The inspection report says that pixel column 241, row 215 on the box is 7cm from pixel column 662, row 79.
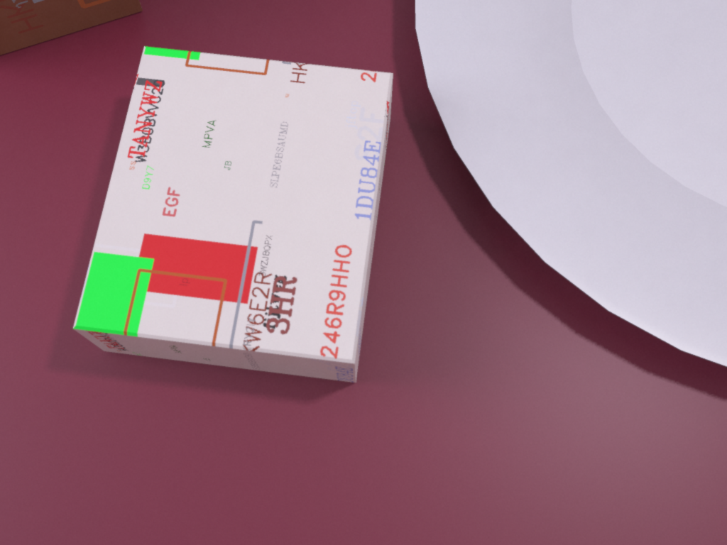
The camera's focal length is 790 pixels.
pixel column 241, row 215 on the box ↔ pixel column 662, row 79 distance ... 7cm
